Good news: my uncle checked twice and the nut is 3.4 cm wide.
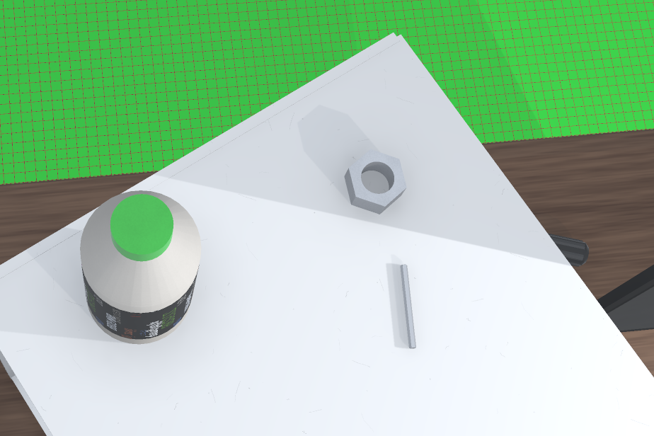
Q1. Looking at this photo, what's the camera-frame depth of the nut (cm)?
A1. 66.3 cm

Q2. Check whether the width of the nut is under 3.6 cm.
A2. Yes

